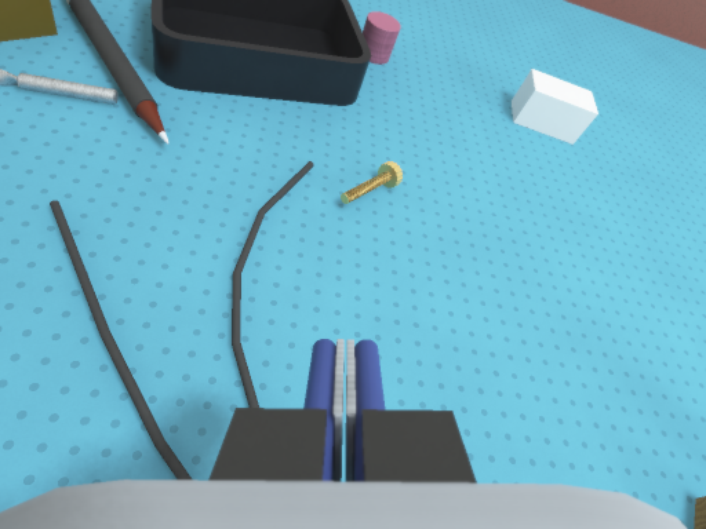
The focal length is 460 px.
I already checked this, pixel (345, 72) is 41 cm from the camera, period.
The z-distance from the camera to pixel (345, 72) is 41 cm.
